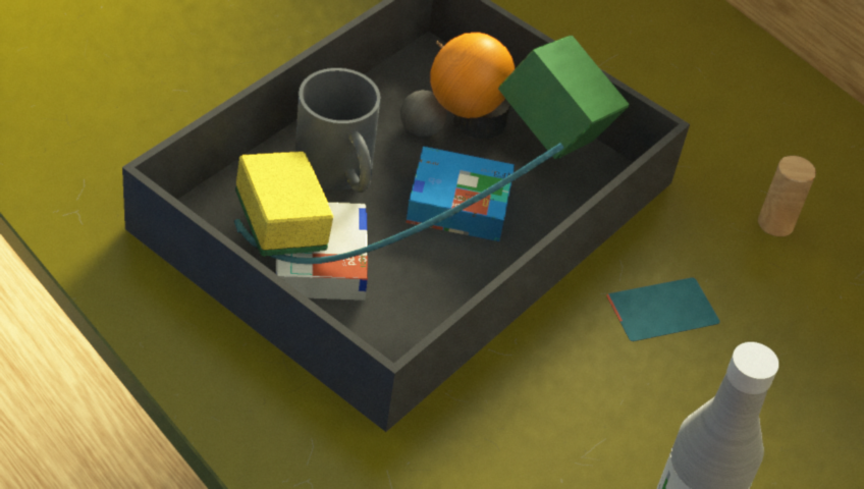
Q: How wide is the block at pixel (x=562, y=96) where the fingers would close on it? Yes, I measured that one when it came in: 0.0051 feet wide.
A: About 0.3 feet, going by the photo. Is 0.0051 feet a typo?
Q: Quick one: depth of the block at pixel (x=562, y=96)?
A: 4.5 feet
